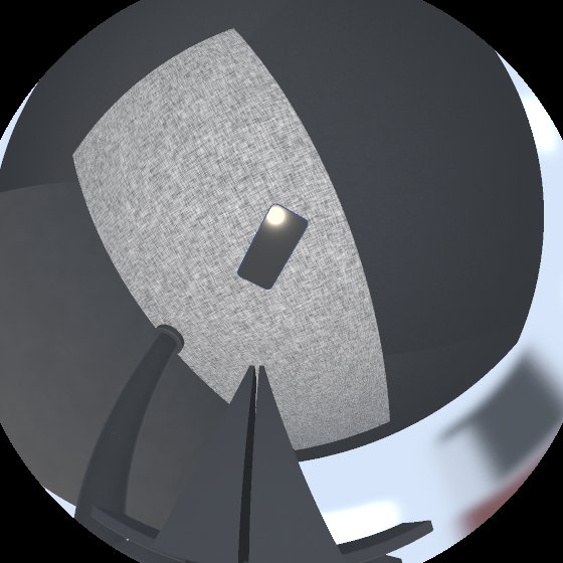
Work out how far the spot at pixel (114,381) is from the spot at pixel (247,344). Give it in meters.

0.397 m

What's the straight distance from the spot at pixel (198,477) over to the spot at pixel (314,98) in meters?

1.447 m

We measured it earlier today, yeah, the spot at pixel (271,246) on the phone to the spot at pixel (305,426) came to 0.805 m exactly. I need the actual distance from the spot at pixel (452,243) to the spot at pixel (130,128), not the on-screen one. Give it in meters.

2.205 m

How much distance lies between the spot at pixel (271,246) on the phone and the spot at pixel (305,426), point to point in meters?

0.805 m

